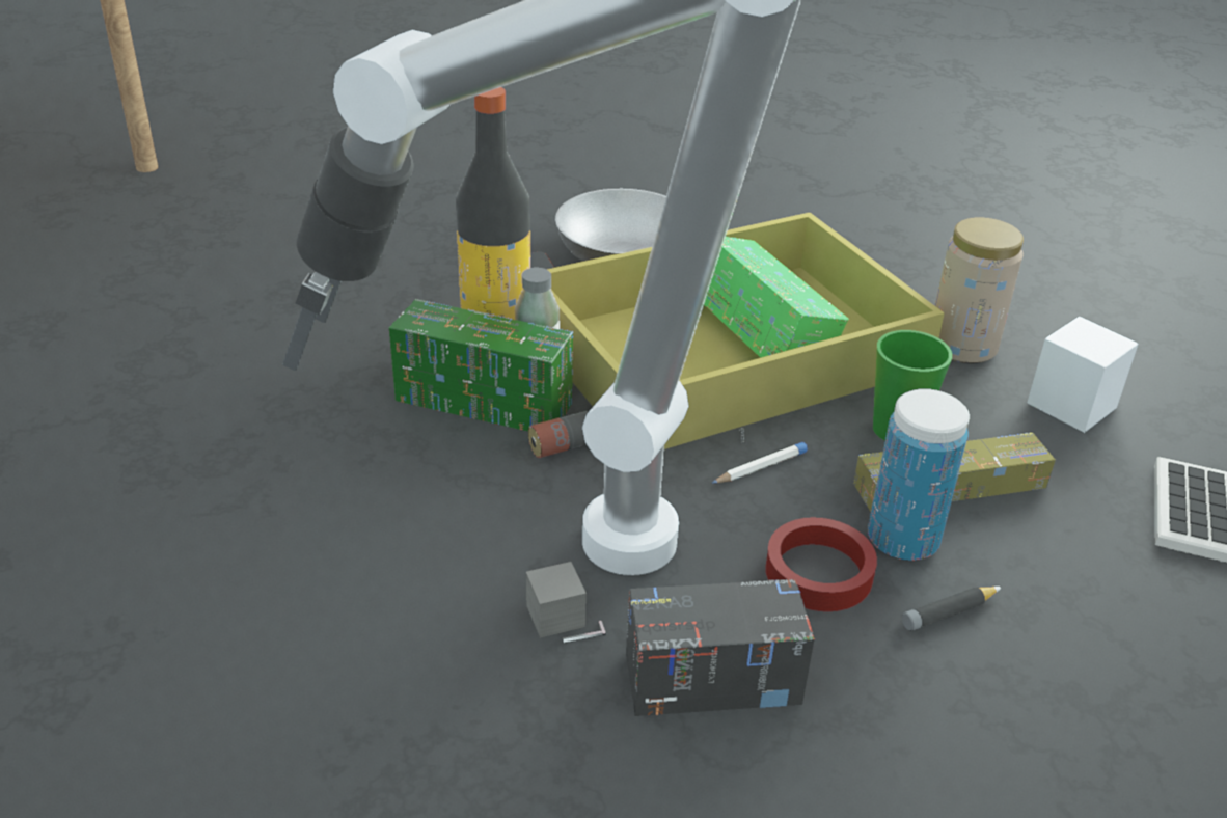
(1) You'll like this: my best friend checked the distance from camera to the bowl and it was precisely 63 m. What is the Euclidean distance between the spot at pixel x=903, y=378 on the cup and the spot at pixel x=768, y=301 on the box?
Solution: roughly 7.6 inches
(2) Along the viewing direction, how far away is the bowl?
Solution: About 62.6 inches, going by the photo. Is 63 m a typo?
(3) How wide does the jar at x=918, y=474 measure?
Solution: roughly 2.6 inches
